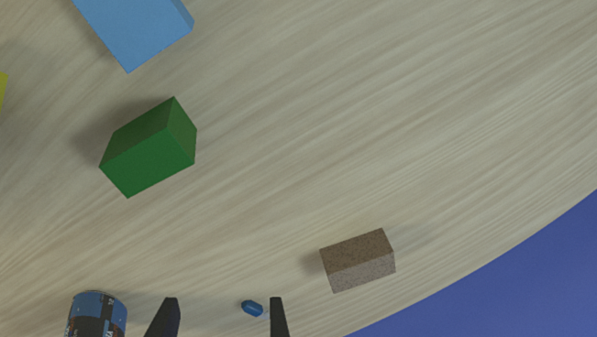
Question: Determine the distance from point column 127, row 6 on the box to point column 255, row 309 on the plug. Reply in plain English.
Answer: approx 32.4 centimeters

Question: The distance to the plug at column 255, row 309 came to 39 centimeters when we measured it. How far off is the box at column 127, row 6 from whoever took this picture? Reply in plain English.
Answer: It's 17.5 centimeters away.

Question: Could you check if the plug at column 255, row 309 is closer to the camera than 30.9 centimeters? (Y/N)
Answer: N.

